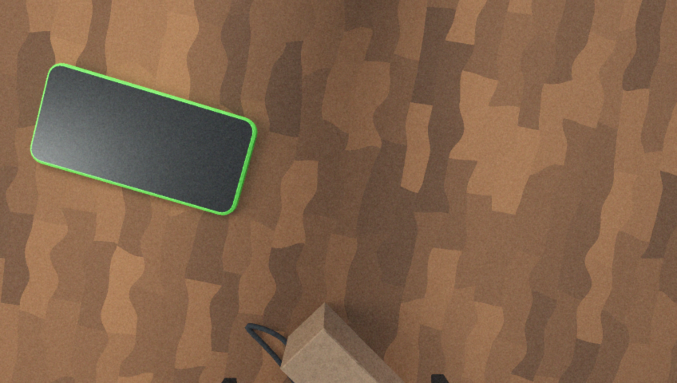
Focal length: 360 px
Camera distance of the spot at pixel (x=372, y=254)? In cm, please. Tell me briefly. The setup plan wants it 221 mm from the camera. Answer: 26.8 centimetres, roughly.
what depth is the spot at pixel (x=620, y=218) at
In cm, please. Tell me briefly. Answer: I'd estimate 27 centimetres.
